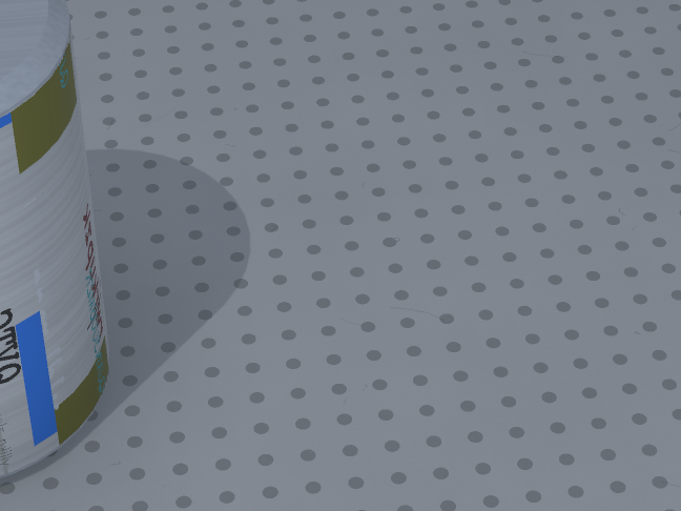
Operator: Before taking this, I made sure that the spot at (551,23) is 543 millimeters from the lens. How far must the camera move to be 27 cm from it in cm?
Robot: 27.3
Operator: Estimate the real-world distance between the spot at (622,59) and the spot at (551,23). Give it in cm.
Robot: 2.3
